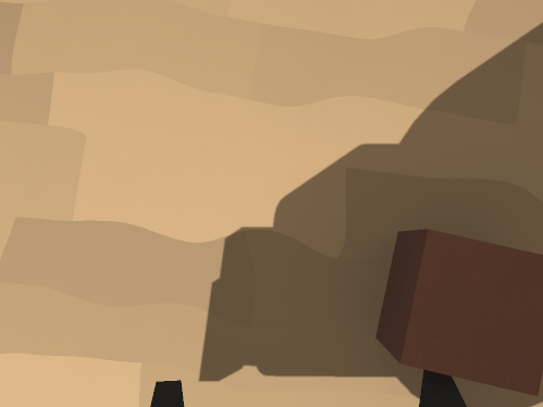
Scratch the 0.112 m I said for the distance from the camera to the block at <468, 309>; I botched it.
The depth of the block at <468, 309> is 0.123 m.
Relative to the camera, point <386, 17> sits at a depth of 0.162 m.
